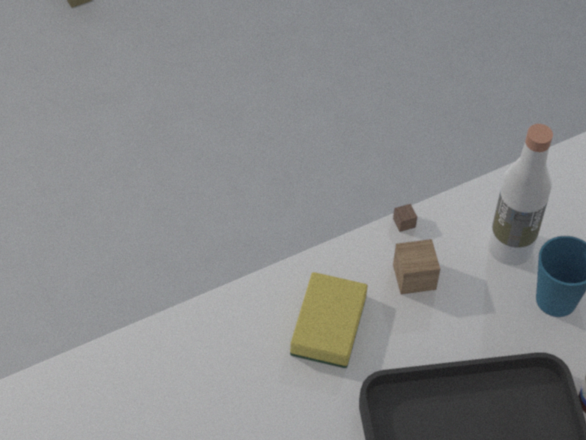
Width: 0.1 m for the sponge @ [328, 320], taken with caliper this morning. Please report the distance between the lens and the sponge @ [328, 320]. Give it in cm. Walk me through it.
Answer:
Actual size ≈ 10.0 cm (given)
Edges: (300, 312), (357, 327)
Size in the image = sqrt((357 - 300)^2 + (327 - 312)^2) = 59 px
Focal length ≈ 1470 px
Depth = focal length * actual size / size in the image = 1470 * 10.0 / 59 = 249.2 cm
